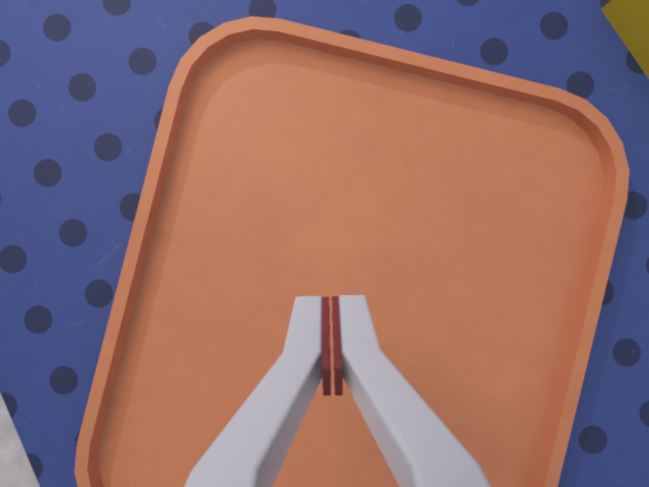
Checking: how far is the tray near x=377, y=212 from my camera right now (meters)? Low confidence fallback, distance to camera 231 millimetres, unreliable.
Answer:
0.2 m
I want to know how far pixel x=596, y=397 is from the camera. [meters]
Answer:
0.202 m
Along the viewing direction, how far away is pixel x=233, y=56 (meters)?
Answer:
0.201 m
